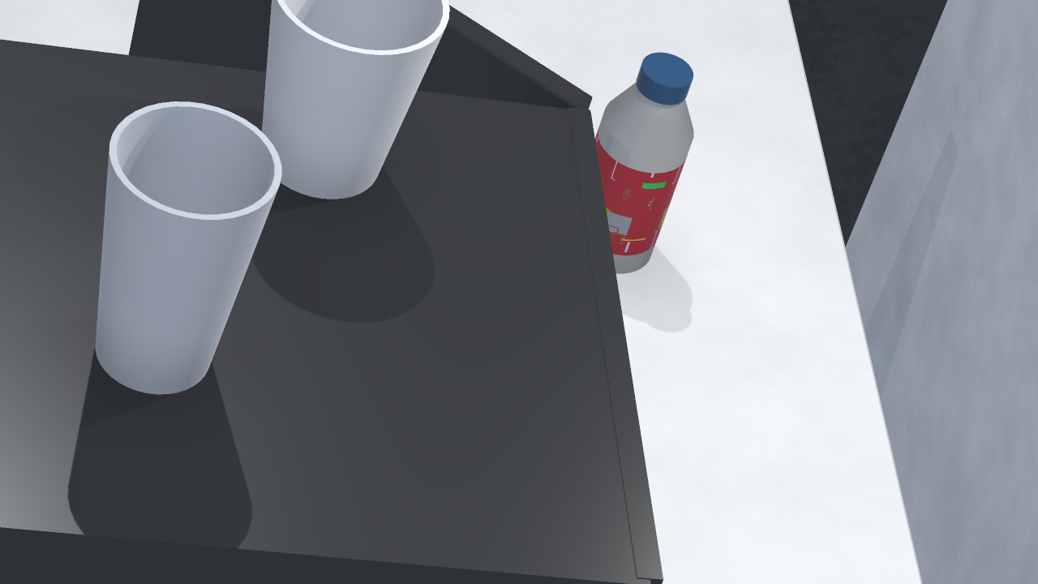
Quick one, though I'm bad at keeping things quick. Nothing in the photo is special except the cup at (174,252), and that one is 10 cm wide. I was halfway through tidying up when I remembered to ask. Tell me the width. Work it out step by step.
Actual size = 10.0 cm (from the question)
No estimate is needed, so the answer is 10.0 cm.
